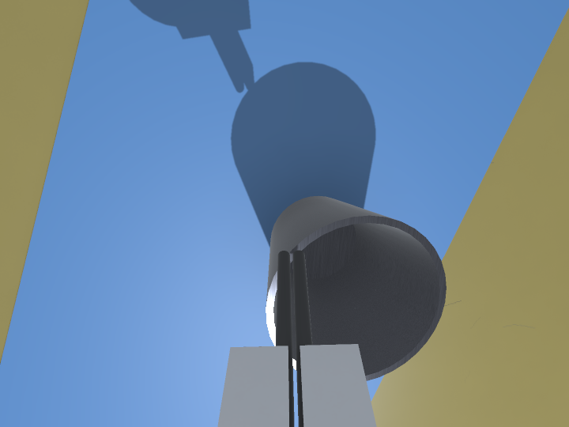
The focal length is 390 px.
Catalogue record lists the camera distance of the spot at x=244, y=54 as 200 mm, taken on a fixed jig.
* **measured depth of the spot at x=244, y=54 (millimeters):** 200
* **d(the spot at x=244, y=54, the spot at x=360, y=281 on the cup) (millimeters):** 136
